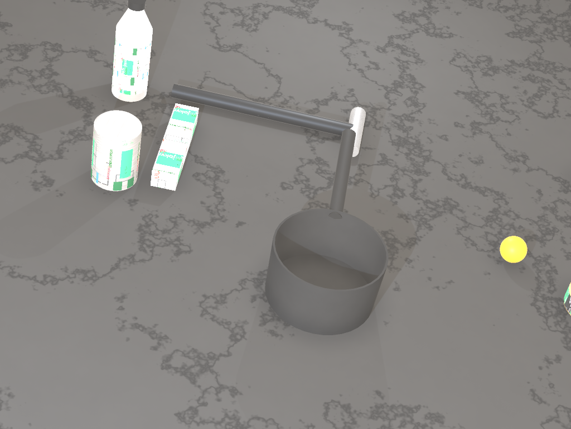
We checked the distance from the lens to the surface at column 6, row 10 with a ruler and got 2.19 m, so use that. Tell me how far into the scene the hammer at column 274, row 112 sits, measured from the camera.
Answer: 2.05 m
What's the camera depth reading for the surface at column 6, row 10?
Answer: 2.19 m
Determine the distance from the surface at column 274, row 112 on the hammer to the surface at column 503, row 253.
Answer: 0.47 m
